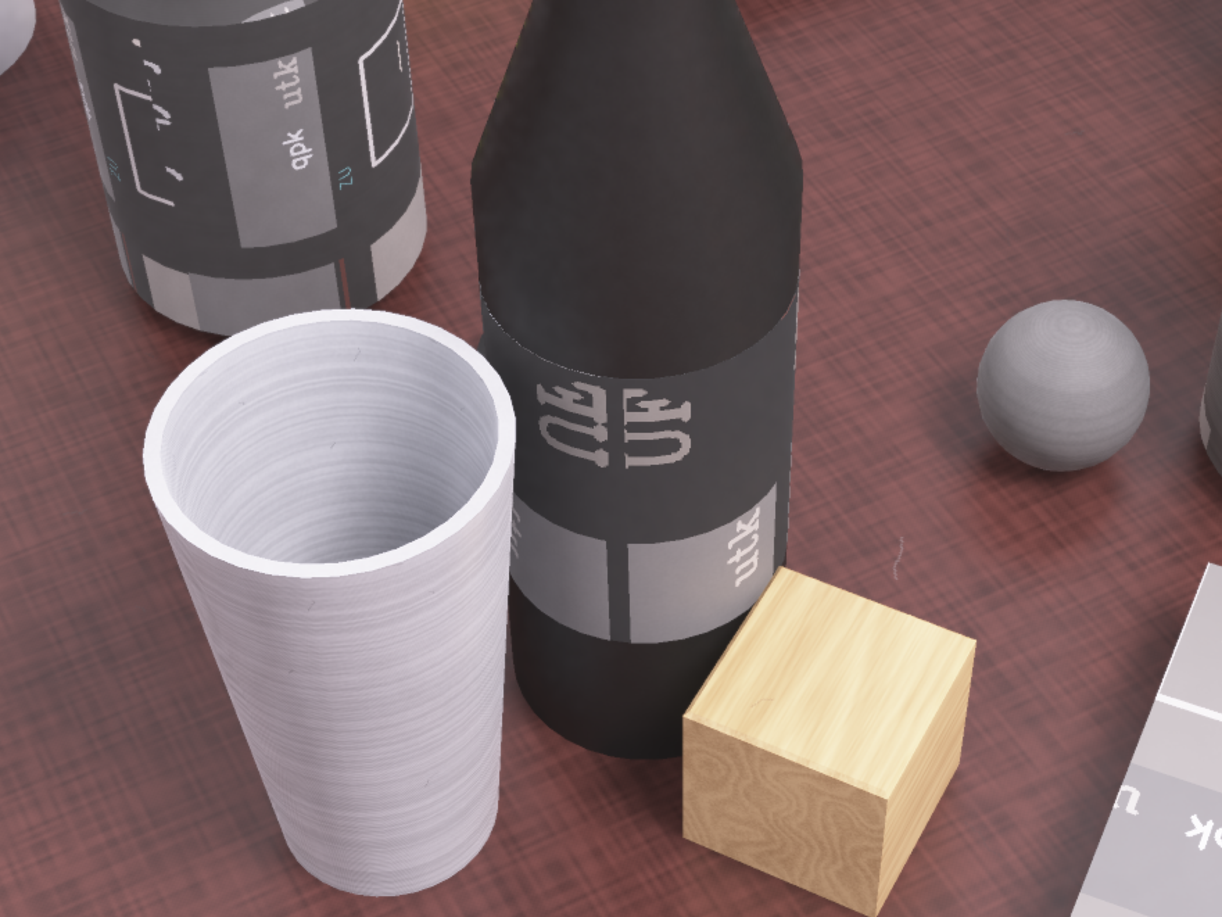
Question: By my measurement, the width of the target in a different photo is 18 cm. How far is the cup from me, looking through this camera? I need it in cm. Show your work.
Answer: Real span ≈ 5.8 cm
Endpoints: (215, 656), (510, 541)
Apparent span = sqrt((510 - 215)^2 + (656 - 541)^2) = 317 px
Focal length ≈ 2420 px
Distance from the camera = focal length * real span / apparent span = 2420 * 5.8 / 317 = 44.3 cm
